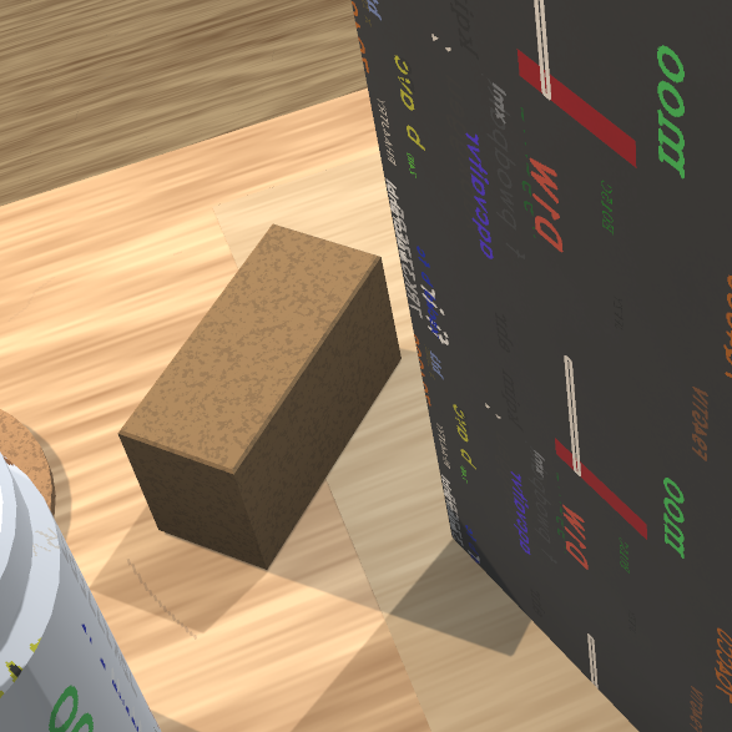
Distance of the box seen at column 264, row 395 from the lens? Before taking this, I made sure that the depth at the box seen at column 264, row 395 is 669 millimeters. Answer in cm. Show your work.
Distance = 66.9 cm (from the question)
No estimate is needed, so the answer is 66.9 cm.
